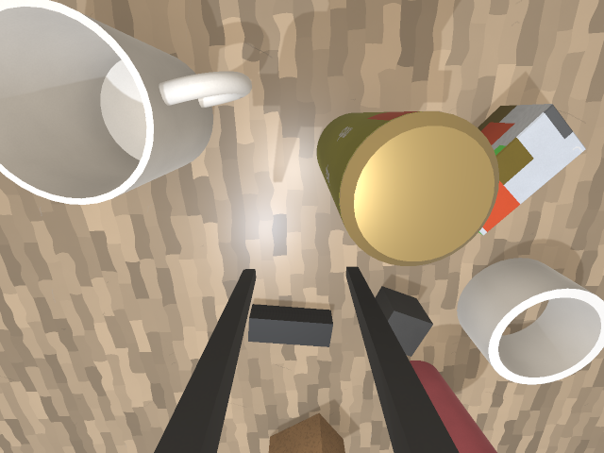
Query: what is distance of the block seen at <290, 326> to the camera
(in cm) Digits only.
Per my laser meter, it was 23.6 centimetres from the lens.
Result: 23.6
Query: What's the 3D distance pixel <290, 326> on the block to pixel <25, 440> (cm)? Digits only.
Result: 31.6
